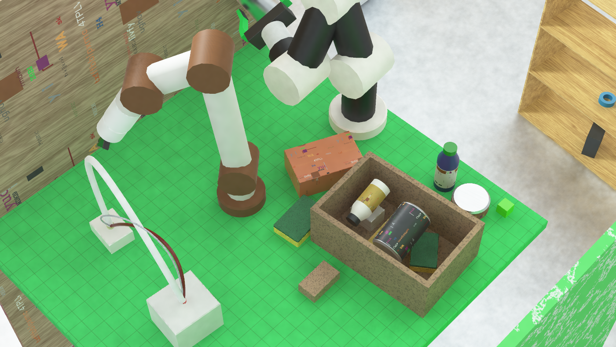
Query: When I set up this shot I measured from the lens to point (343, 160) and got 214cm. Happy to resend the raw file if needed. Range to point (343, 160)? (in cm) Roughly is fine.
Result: 214
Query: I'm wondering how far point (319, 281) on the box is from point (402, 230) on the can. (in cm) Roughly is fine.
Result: 20
